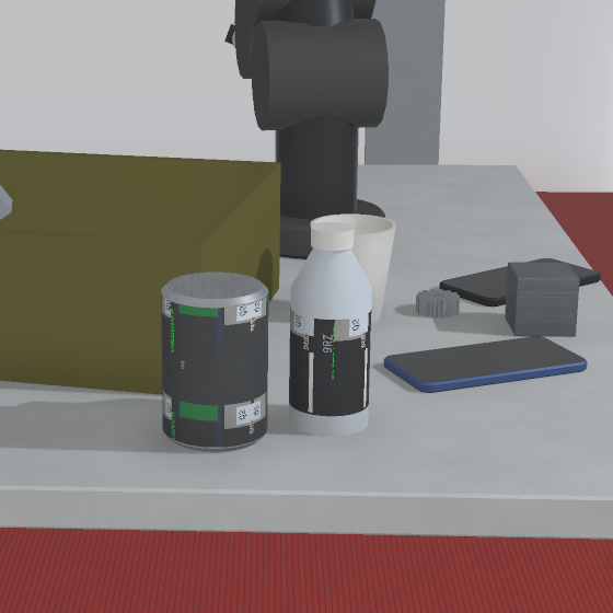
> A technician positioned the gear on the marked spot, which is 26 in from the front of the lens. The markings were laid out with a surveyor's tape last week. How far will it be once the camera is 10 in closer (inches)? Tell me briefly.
That comes to 16 in.
